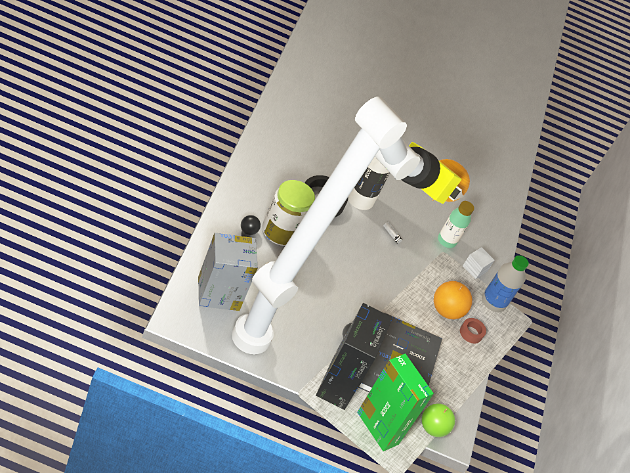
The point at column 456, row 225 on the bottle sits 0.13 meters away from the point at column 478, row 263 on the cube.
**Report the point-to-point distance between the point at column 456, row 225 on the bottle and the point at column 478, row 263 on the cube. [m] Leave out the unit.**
0.13

